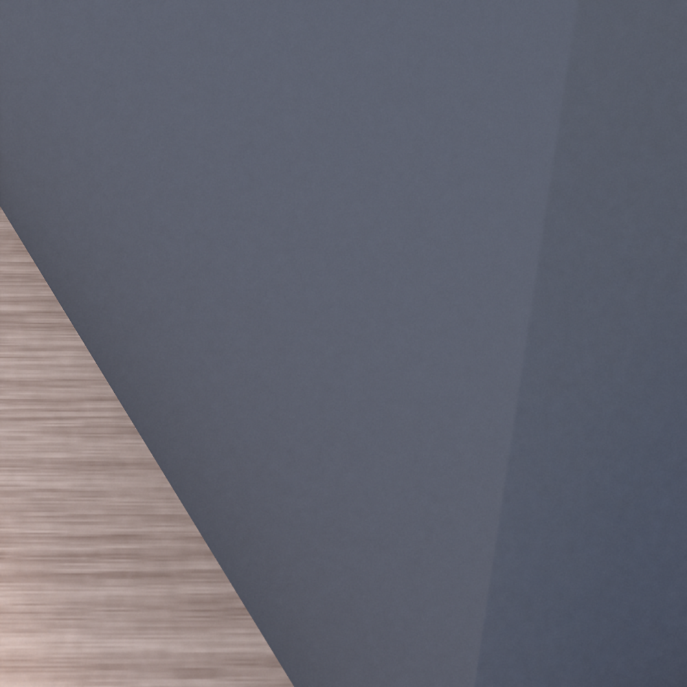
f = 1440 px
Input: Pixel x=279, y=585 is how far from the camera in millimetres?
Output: Around 318 millimetres.
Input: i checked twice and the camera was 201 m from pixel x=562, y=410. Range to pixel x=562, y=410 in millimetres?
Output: I think there's been a mix-up: it looks like 201 millimetres, not 201 m.
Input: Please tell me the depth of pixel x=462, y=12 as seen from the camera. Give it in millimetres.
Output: Around 176 millimetres.
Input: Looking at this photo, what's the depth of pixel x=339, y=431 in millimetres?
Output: Around 256 millimetres.
